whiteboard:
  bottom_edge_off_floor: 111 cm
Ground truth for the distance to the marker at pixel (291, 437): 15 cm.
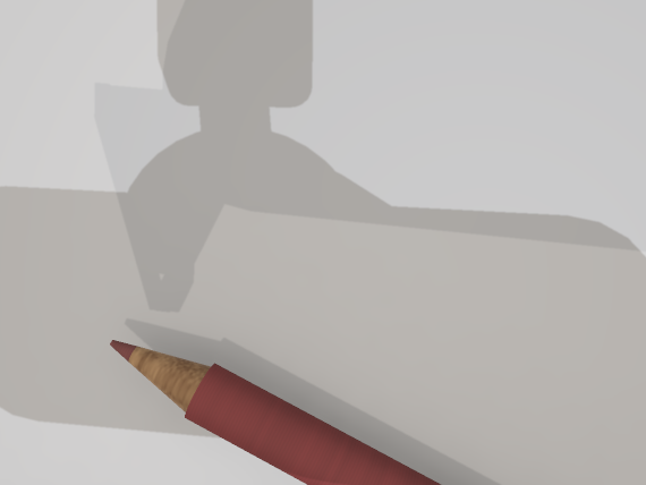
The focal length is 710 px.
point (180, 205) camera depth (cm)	16
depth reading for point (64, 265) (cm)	17
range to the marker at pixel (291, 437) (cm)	15
